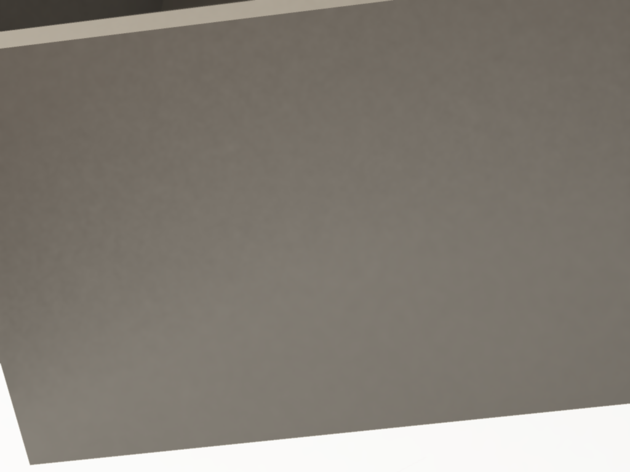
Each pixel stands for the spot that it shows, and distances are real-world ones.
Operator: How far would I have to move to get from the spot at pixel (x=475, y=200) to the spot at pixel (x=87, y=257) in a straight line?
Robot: approx. 9.6 centimetres
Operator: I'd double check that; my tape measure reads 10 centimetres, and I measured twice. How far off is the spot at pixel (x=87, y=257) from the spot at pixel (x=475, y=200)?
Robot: 10 centimetres
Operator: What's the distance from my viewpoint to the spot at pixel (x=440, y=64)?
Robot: approx. 39.6 centimetres
